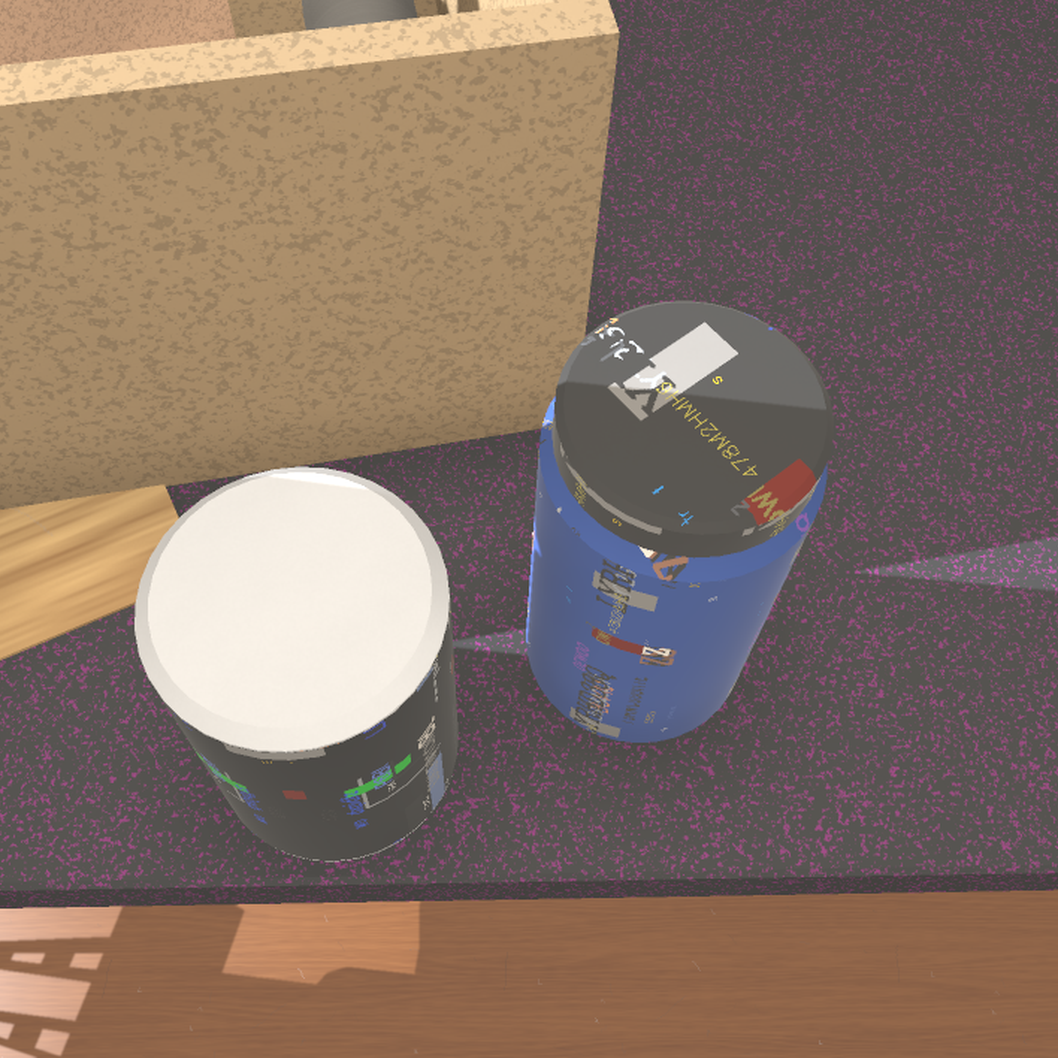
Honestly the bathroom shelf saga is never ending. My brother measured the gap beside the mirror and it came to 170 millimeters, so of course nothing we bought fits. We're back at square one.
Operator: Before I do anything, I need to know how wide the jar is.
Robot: 64 millimeters
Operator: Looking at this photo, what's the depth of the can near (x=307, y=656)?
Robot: 280 millimeters
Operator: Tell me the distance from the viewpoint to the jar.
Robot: 267 millimeters
